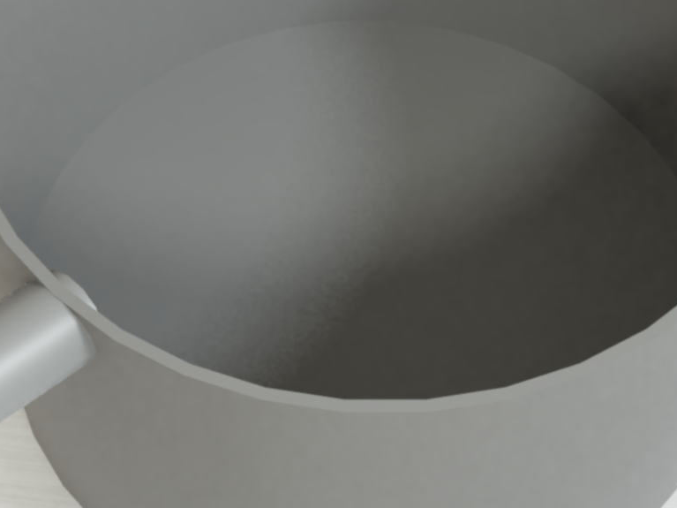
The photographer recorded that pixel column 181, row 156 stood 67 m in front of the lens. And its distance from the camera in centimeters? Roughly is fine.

67 m can't be right. It looks like about 67cm.

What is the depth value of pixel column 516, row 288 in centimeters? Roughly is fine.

Its depth is about 65cm.

